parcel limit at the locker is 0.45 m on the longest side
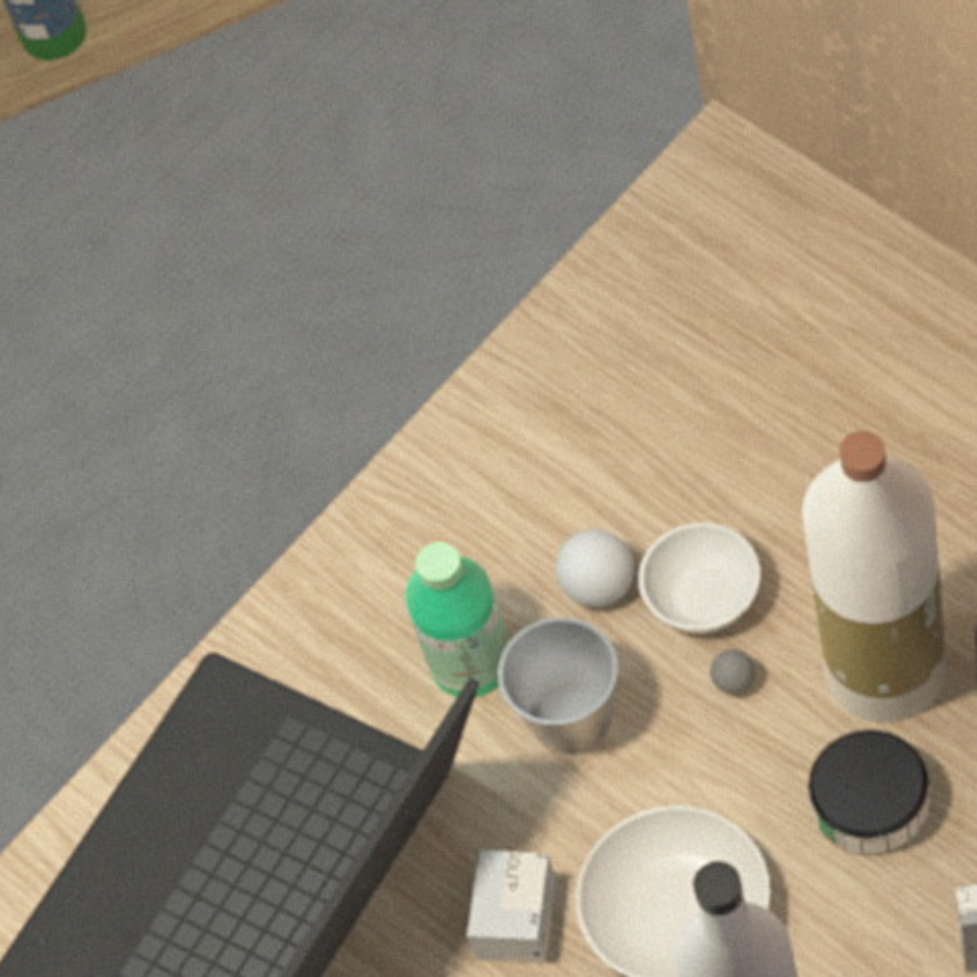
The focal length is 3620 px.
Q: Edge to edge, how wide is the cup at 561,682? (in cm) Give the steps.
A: Depth: about 259.3 cm
Edges: (500, 686), (614, 686)
Apparent size = 614 - 500 = 114 px
Real size = depth * apparent size / focal length = 259.3 * 114 / 3620 = 8.2 cm
